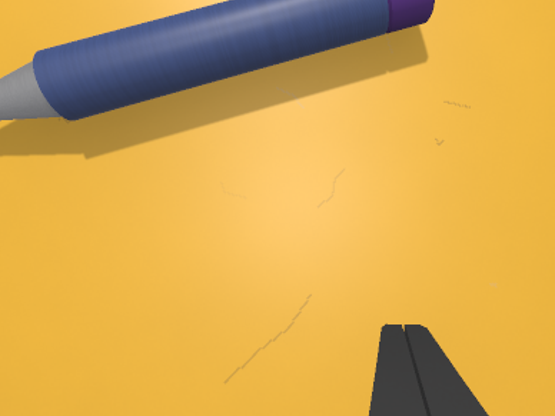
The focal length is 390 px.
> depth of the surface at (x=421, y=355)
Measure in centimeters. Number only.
7.8
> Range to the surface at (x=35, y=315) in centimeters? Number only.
11.7
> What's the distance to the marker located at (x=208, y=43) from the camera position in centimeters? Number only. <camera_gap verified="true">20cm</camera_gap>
20
